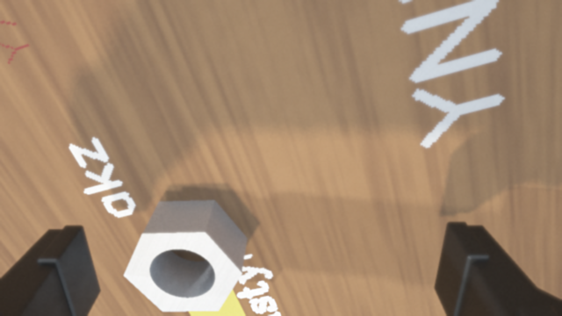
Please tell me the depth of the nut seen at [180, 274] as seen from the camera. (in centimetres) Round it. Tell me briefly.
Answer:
14cm from the camera.
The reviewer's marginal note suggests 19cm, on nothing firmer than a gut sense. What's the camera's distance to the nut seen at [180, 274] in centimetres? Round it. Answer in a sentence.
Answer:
I'd say 14cm.
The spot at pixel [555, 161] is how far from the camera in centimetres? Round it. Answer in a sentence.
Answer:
The spot at pixel [555, 161] sits about 12cm away.
